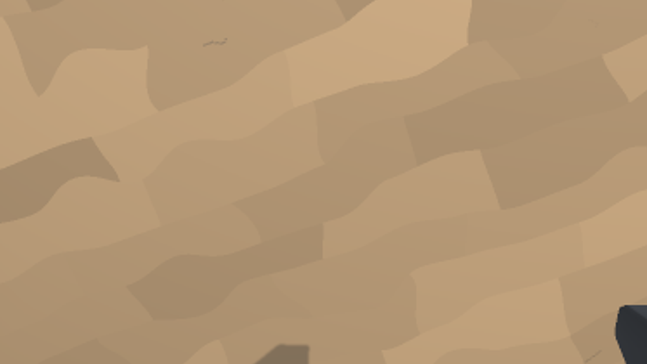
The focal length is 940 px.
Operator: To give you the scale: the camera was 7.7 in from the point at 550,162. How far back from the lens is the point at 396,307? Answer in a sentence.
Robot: Relative to the camera, the point at 396,307 sits at a depth of 8.2 in.
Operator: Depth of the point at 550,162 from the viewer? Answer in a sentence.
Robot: In camera coordinates, the point at 550,162 has a depth of 7.7 in.
